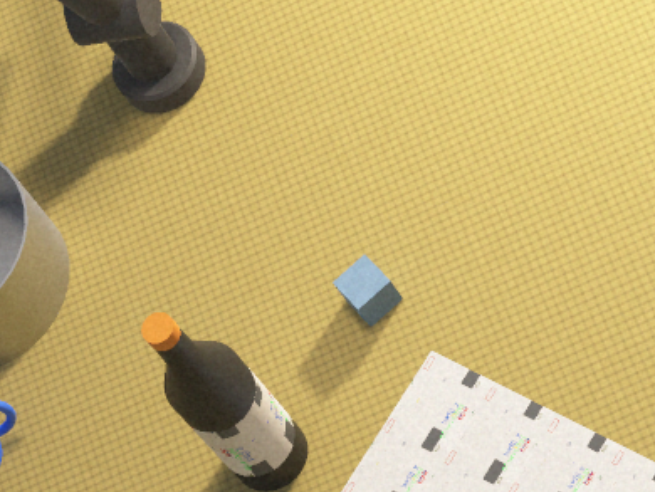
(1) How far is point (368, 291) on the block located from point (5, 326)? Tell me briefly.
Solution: Looks like 1.2 ft.
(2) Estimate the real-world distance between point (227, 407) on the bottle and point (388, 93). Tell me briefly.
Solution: Estimated: 1.5 ft.
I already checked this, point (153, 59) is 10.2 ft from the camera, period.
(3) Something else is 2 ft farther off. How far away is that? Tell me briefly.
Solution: It works out to 12.2 ft.
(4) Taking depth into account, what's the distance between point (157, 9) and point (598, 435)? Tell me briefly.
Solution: 2.1 ft
